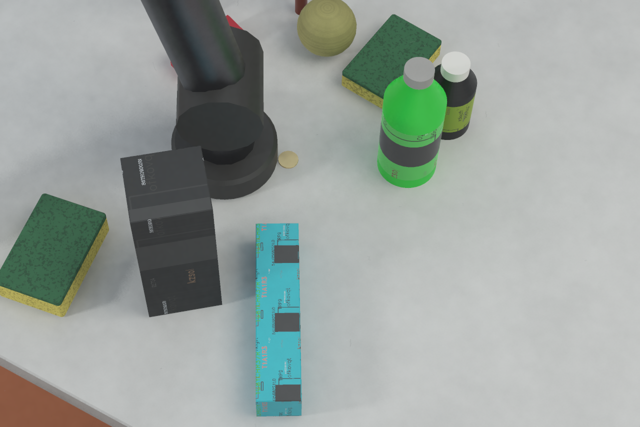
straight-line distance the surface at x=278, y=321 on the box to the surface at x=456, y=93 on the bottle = 0.31 m
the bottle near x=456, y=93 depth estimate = 1.39 m
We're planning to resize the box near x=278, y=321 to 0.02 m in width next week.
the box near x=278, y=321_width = 0.04 m
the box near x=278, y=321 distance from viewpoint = 1.3 m
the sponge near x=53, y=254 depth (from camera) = 1.34 m
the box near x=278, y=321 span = 0.2 m
